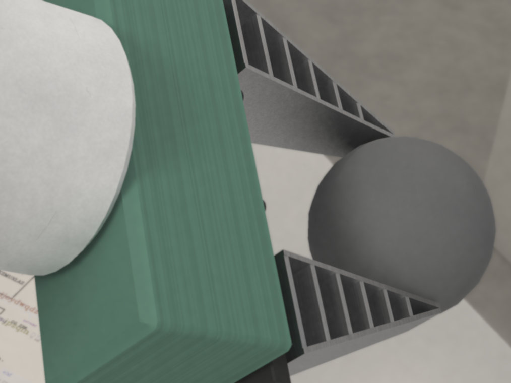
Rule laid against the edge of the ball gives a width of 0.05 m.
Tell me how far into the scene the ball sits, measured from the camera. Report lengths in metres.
around 0.34 m
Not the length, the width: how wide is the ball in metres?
0.05 m
